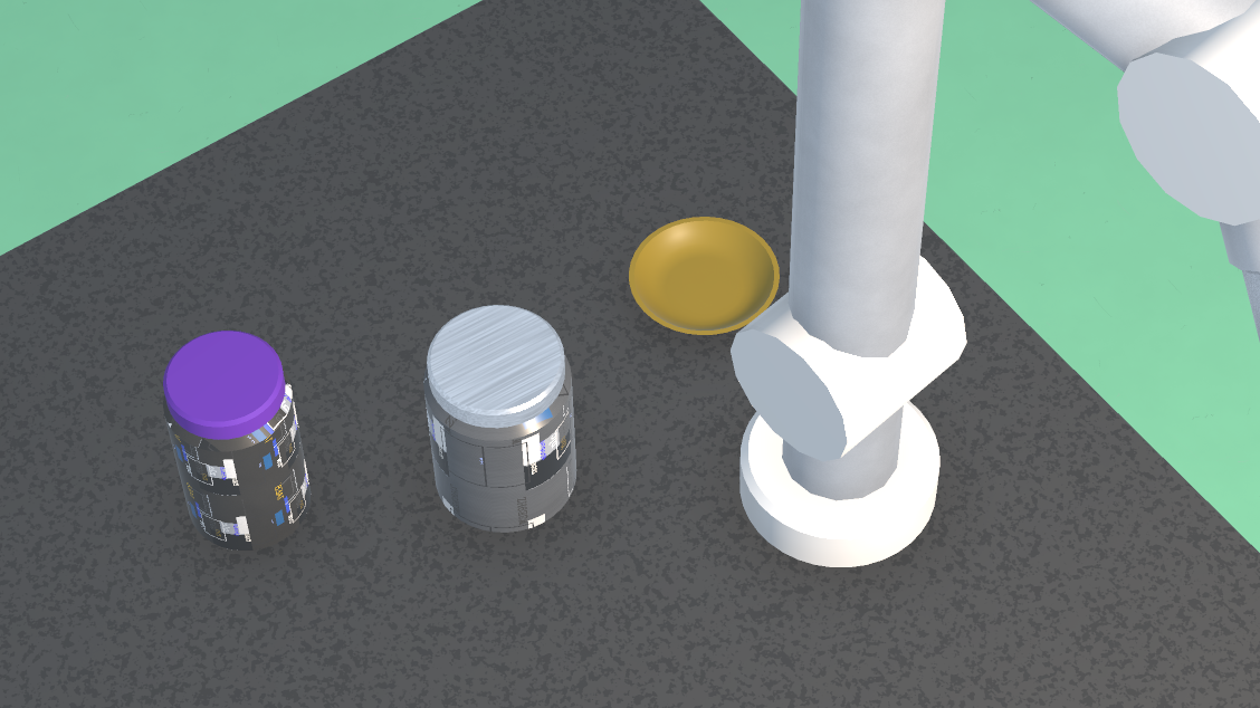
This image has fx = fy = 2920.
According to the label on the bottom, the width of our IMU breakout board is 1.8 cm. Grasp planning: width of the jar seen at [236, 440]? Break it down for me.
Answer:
Distance from the camera ≈ 150.8 cm
Edge pixels: (174, 455), (297, 425)
Span in pixels = √((297 - 174)² + (455 - 425)²) = 127 px
Physical span = distance from the camera × span in pixels / focal length = 150.8 × 127 / 2920 = 6.6 cm
